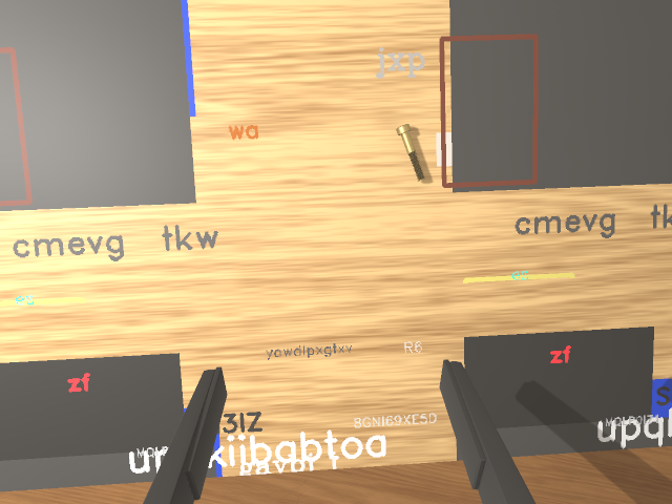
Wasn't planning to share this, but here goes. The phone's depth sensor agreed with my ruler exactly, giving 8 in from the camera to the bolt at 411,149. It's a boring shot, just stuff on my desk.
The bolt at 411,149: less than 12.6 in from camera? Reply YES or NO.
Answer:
YES
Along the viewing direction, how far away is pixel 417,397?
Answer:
That's 8.7 in.
